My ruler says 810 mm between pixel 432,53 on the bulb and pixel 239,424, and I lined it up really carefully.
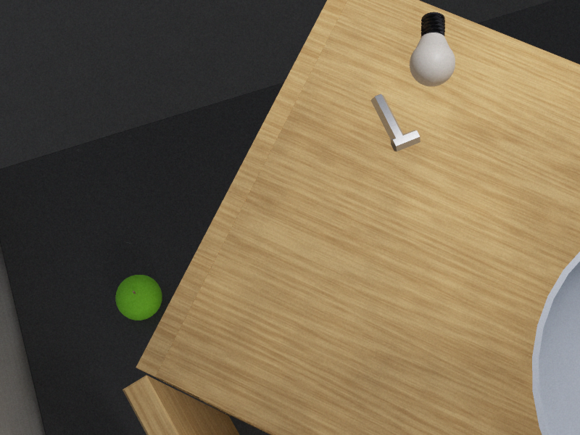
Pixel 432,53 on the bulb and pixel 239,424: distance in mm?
810 mm
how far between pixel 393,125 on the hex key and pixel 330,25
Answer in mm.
90 mm
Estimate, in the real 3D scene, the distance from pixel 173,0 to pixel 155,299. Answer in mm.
It comes to 1774 mm.
